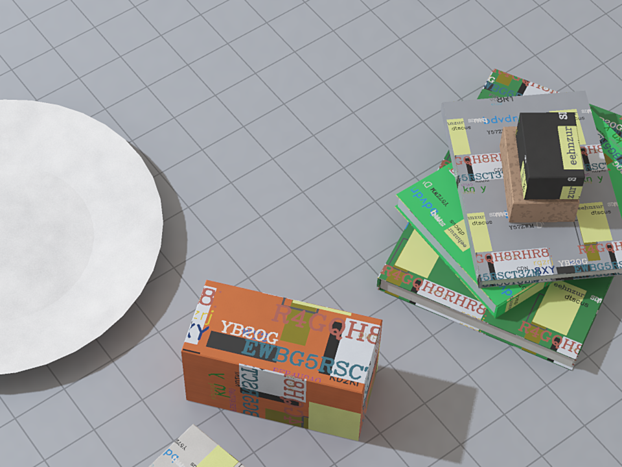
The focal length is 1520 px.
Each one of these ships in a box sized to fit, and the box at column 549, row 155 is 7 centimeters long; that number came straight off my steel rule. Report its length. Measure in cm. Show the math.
Real size ~ 7.0 cm (your figure)
There's nothing to calculate: the length is 7.0 cm.
